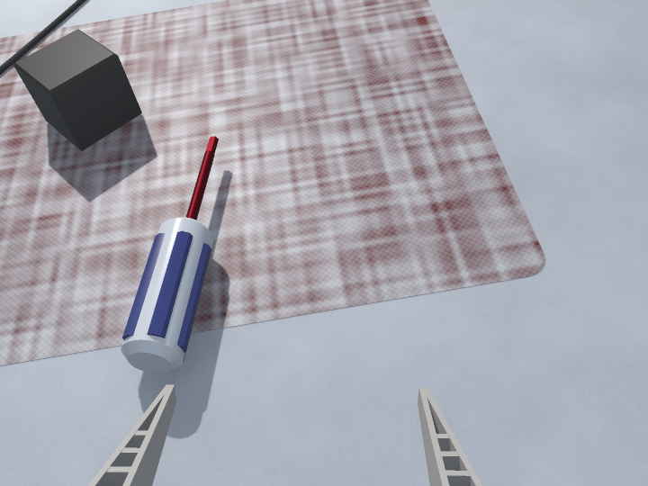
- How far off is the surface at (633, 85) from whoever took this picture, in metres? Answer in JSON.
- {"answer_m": 0.288}
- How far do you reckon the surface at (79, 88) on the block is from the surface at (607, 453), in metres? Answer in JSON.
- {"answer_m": 0.256}
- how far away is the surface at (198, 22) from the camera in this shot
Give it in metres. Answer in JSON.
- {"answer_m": 0.361}
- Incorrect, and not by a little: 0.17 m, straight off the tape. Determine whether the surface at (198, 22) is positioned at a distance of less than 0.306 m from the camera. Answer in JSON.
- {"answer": true}
